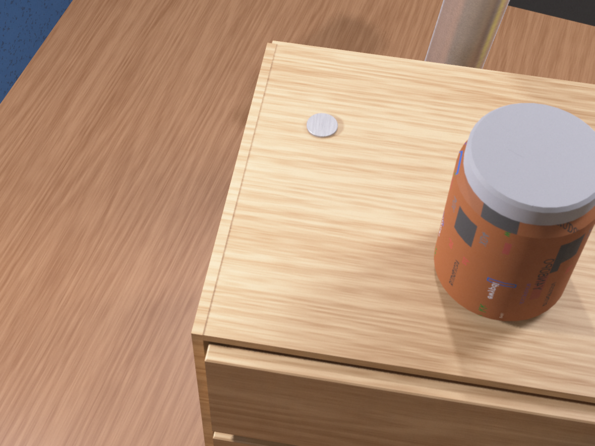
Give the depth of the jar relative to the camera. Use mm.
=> 512
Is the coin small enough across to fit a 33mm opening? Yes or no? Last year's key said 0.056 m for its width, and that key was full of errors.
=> yes
